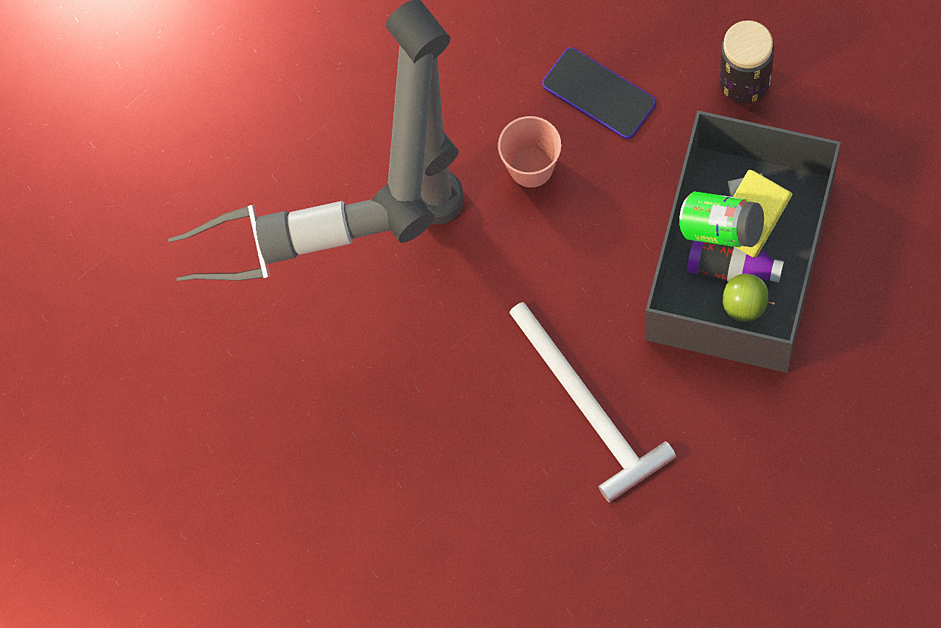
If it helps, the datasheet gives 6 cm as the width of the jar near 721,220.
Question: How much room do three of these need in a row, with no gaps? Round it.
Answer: 18 cm

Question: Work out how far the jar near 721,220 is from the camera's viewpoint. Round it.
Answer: 378 cm

